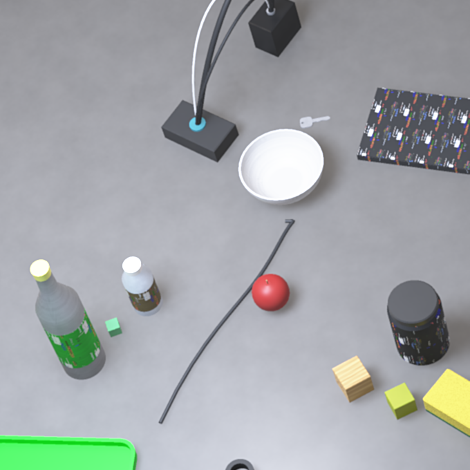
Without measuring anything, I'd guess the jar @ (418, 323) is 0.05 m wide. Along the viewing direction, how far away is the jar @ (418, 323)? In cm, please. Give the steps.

True span: about 8.7 cm
Edge pixels: (391, 328), (444, 316)
Apparent span = sqrt((444 - 391)^2 + (328 - 316)^2) = 54 px
Focal length: about 2370 px
Depth = focal length * true span / apparent span = 2370 * 8.7 / 54 = 381.8 cm
